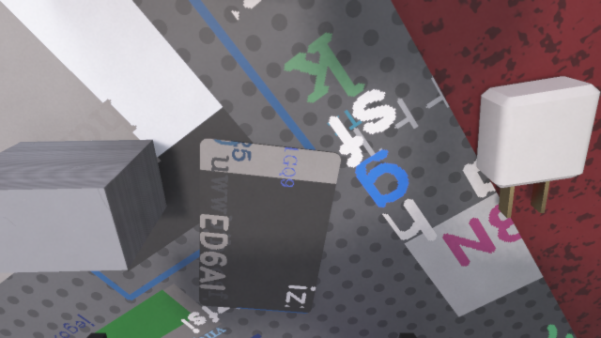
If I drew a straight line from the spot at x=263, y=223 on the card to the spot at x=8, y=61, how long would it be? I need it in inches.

4.2 inches or so.

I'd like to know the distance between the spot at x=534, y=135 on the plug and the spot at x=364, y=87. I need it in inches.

Approximately 2.3 inches.

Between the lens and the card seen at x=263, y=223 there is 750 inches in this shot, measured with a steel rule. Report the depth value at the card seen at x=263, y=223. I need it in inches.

That 750 inches doesn't fit this picture. I'd estimate 5.8 inches.

